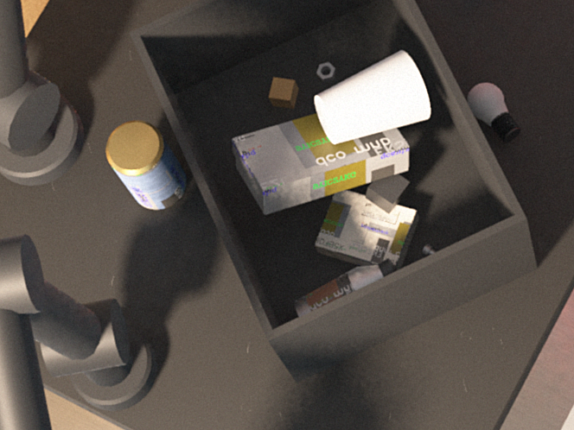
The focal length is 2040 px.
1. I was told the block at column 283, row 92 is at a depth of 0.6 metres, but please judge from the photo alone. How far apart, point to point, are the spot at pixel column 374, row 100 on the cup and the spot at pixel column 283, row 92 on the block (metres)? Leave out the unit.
0.2
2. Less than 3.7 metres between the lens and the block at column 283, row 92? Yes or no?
Yes.
